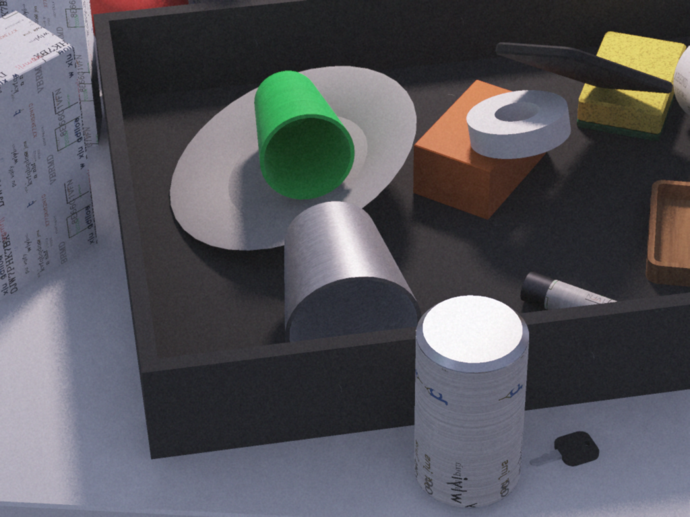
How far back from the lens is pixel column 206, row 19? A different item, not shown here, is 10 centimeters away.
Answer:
About 152.2 centimeters.
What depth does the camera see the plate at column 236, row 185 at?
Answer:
About 145.7 centimeters.
